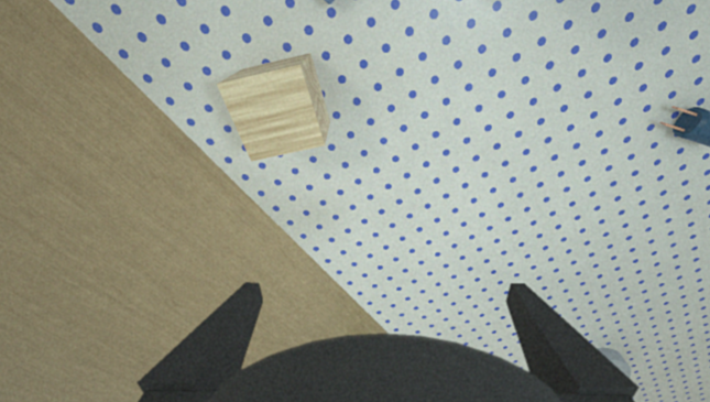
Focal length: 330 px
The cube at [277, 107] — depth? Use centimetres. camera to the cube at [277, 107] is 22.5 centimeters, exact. 22.5 centimetres
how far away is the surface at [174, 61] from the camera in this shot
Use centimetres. 26.4 centimetres
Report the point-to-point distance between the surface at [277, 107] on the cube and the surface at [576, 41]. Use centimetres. 23.9 centimetres
